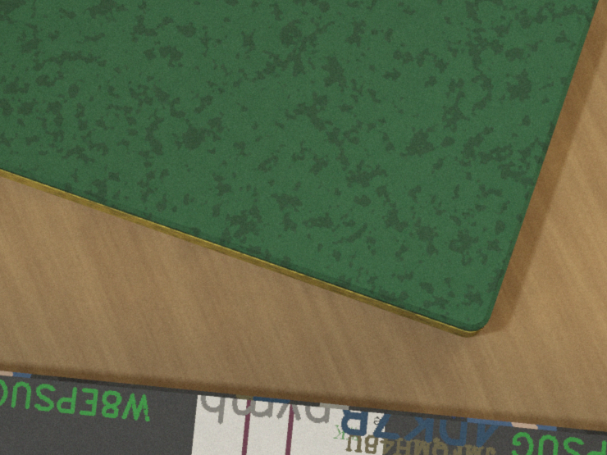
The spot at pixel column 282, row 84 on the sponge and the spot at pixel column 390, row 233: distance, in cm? 3.5 centimetres.
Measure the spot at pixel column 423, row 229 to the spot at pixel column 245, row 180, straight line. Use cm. 3.5 centimetres.
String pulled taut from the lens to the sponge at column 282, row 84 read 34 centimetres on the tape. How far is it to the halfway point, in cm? 17 centimetres.
